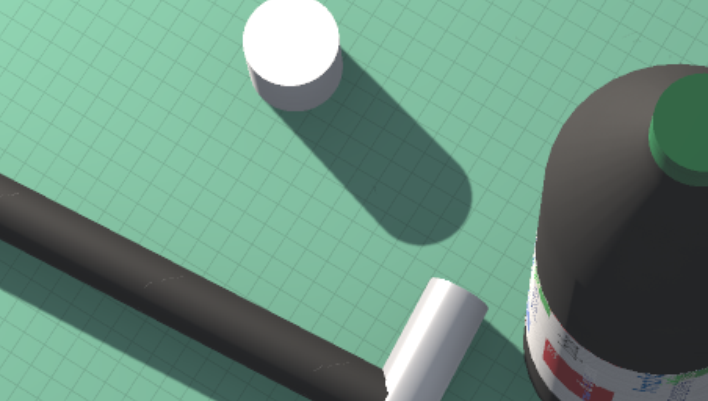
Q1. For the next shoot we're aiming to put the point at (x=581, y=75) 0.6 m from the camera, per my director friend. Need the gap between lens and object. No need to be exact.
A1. In camera coordinates, the point at (x=581, y=75) has a depth of 1.06 m.

